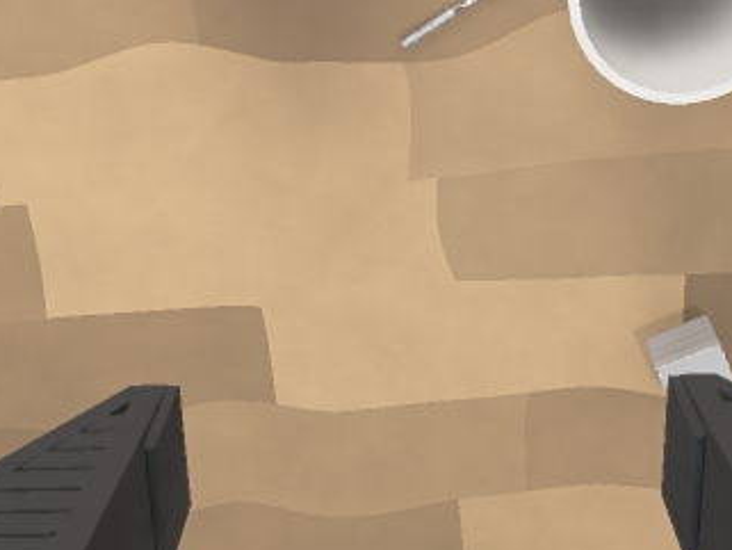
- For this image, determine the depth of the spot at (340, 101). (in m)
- 0.45 m
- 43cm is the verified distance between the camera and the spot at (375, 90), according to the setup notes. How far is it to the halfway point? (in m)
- 0.215 m
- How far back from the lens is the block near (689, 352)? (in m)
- 0.441 m
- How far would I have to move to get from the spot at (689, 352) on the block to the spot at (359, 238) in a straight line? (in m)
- 0.134 m
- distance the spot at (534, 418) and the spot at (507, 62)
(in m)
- 0.151 m
